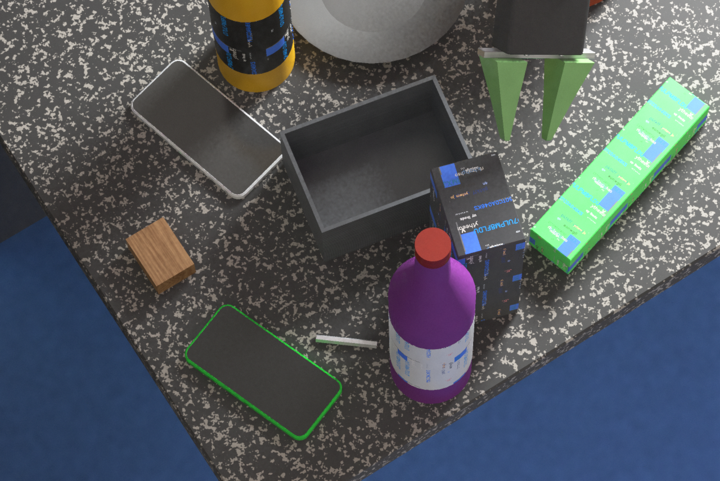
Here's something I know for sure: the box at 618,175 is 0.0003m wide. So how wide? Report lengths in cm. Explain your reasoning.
0.0003m can't be right, so I'll go by the picture.
Depth ~ 240.3 cm
Edges: (598, 156), (640, 194)
Size in the image = sqrt((640 - 598)**2 + (194 - 156)**2) = 57 px
Focal length ~ 2540 px
Real size = depth * size in the image / focal length = 240.3 * 57 / 2540 = 5.4 cm
